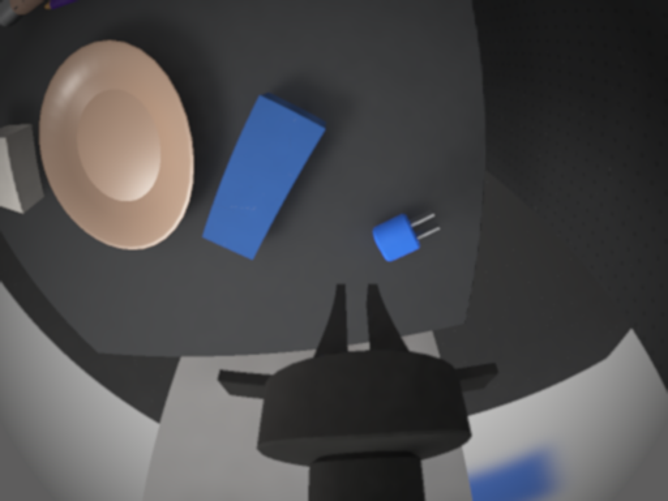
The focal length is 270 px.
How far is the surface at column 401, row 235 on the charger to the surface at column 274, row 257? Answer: 10.4 cm.
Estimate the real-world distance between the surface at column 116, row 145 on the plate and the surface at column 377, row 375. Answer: 22.6 cm.
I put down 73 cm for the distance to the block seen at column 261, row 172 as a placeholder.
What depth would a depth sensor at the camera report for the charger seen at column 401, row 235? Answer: 18.4 cm.
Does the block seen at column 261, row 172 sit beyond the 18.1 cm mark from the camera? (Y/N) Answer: N.
